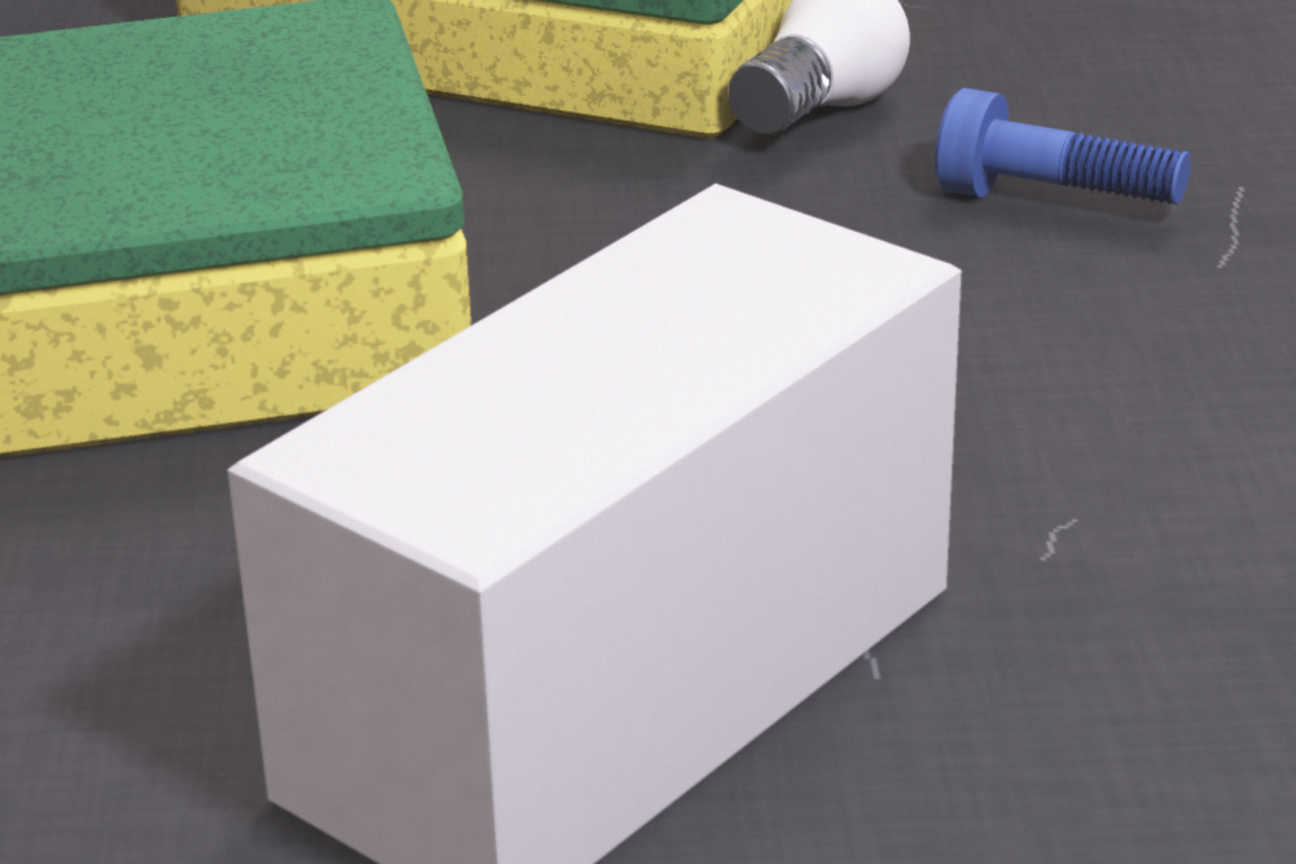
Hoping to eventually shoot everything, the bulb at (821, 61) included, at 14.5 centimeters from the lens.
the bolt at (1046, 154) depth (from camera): 40 centimeters.
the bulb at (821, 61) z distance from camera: 42.2 centimeters.
